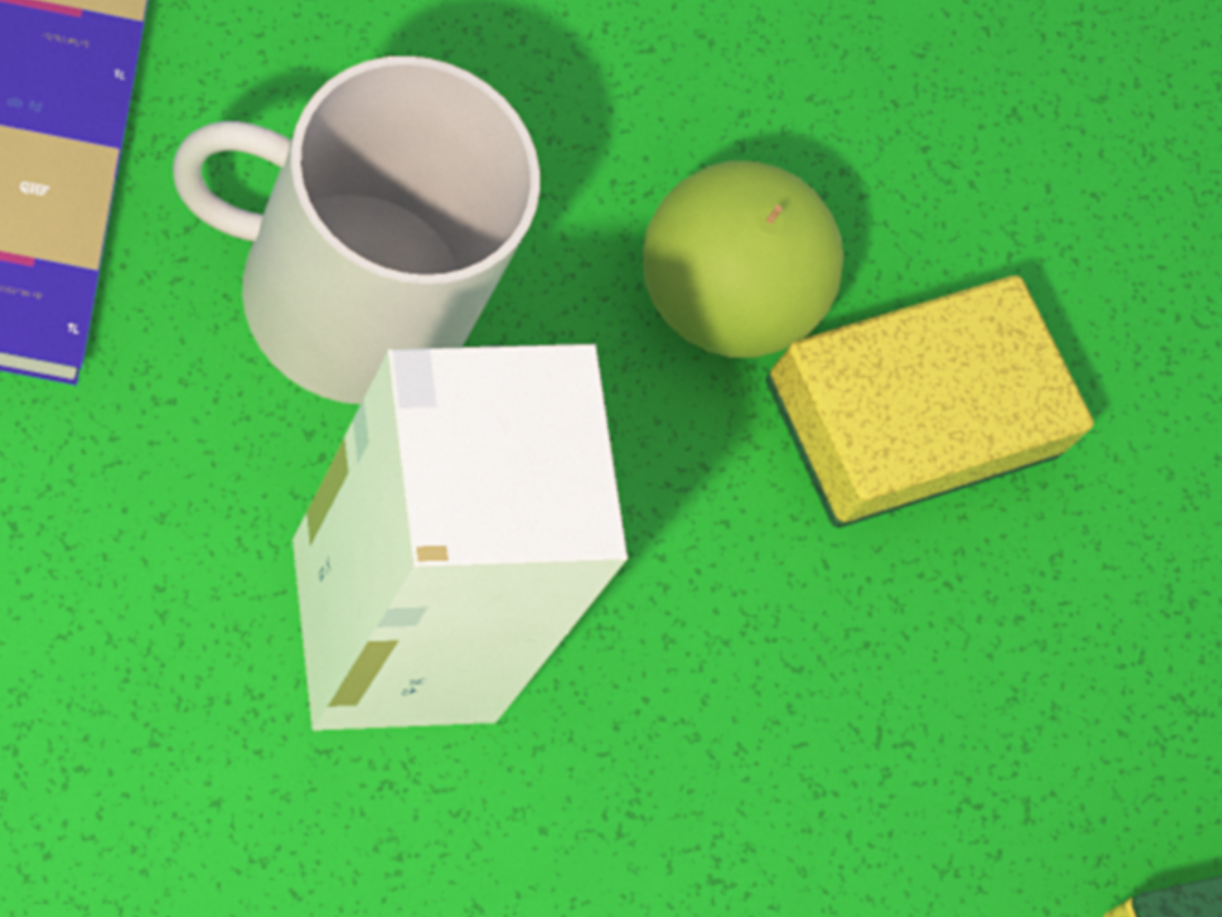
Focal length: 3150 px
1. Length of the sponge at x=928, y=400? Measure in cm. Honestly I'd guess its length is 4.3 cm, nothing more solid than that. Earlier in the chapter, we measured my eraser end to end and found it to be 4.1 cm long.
10.4
